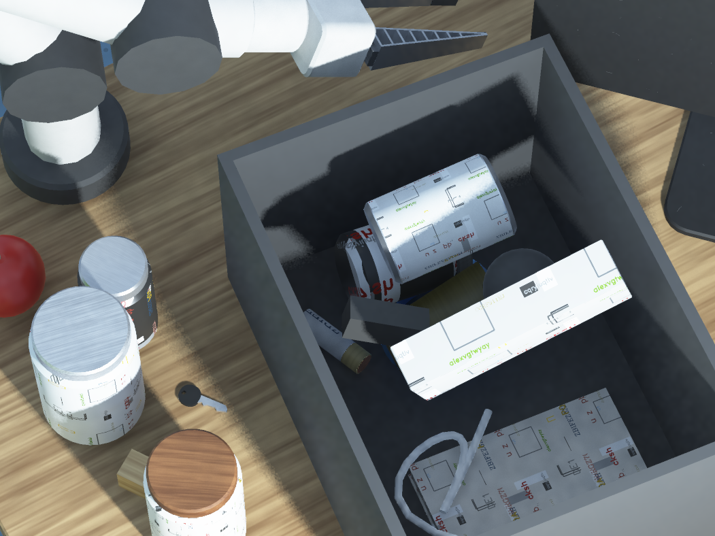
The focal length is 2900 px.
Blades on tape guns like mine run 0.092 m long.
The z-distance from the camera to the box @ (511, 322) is 2.3 m.
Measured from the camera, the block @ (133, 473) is 2.5 m away.
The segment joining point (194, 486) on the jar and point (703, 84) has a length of 0.6 m.
